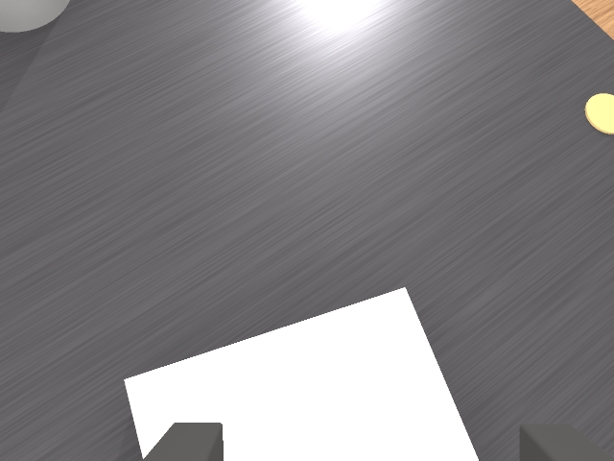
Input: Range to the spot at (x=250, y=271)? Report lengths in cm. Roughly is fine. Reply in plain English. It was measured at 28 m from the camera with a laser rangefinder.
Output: About 28 centimeters, going by the photo. Is 28 m a typo?
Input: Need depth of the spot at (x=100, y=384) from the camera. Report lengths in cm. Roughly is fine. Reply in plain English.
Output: The spot at (x=100, y=384) sits about 26 centimeters away.
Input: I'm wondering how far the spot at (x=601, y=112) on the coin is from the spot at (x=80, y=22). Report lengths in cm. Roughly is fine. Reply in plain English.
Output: It's about 29 centimeters.
